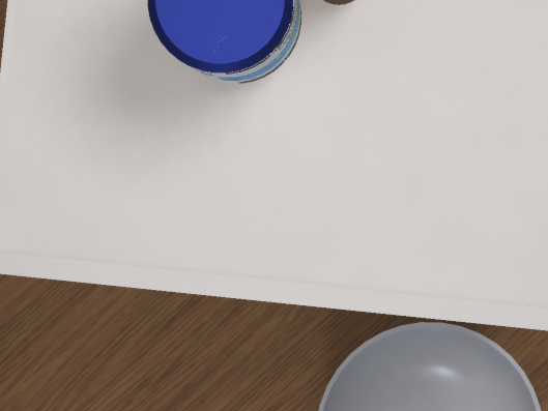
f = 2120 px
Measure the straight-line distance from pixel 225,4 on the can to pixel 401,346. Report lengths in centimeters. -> 53.1
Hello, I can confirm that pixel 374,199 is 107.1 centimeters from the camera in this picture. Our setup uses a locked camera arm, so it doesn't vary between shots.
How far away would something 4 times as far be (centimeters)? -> 428.4
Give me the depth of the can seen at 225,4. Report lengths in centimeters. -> 95
